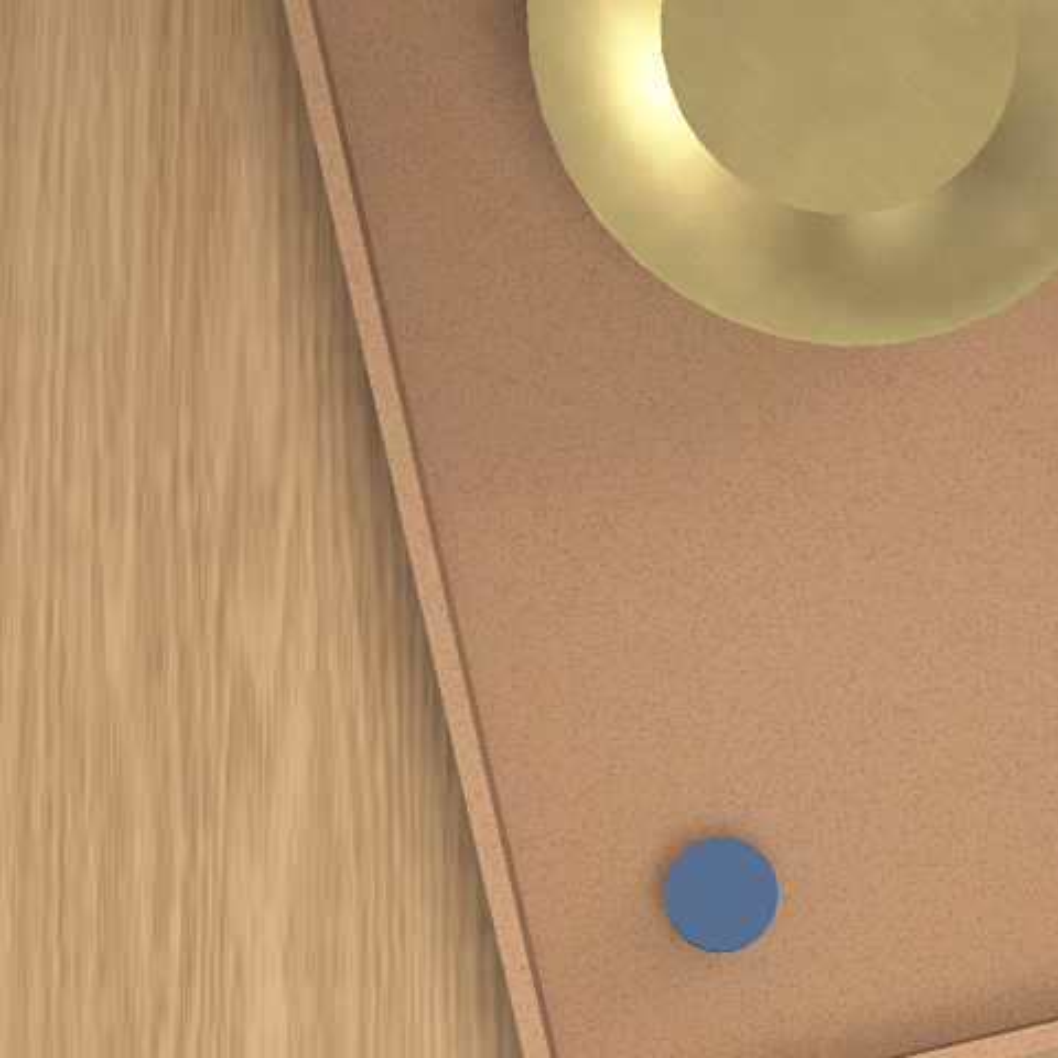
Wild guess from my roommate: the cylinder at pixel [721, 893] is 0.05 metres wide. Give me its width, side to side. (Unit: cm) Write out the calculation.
Distance from the camera ≈ 119.9 cm
Endpoints: (664, 893), (776, 893)
Size in the image = 776 − 664 = 112 px
Focal length ≈ 3620 px
Actual size = distance from the camera × size in the image / focal length = 119.9 × 112 / 3620 = 3.7 cm
